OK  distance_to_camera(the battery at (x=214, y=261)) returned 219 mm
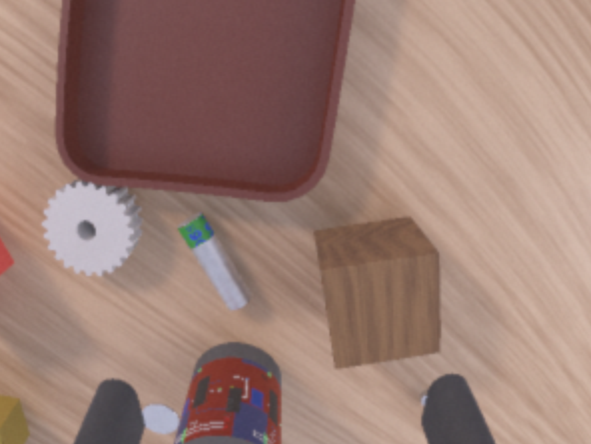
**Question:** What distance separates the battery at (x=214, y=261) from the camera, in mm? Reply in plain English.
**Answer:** 219 mm, going by the figure you gave.

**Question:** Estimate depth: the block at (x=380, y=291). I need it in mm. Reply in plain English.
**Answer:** The depth is 187 mm.

